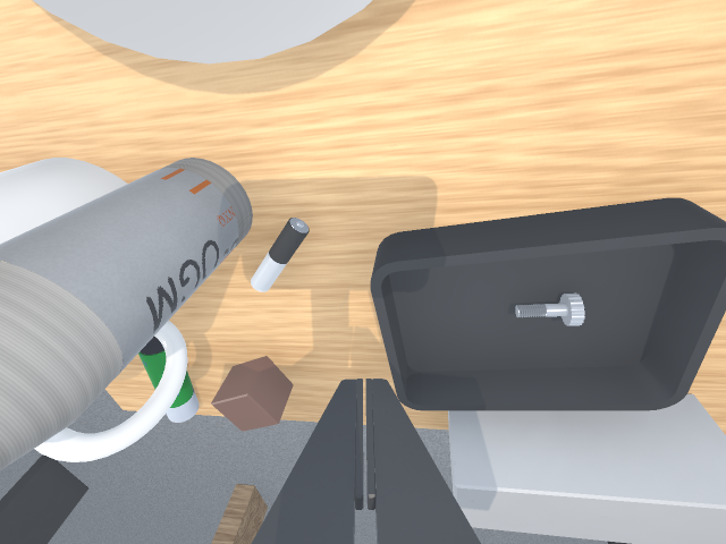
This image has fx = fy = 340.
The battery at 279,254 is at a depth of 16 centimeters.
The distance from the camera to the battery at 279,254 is 16 centimeters.
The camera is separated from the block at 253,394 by 19.8 centimeters.
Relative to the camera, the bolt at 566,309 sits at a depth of 15.2 centimeters.
